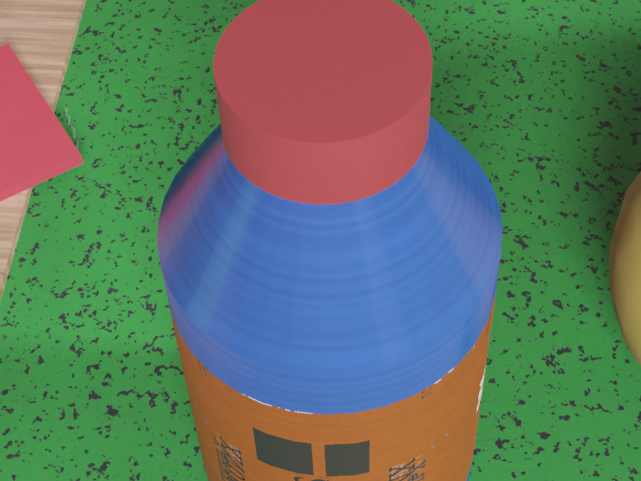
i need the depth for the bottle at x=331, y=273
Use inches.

7.2

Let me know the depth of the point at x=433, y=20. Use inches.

13.9

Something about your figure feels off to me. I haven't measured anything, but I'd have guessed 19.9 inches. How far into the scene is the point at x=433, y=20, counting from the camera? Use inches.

13.9

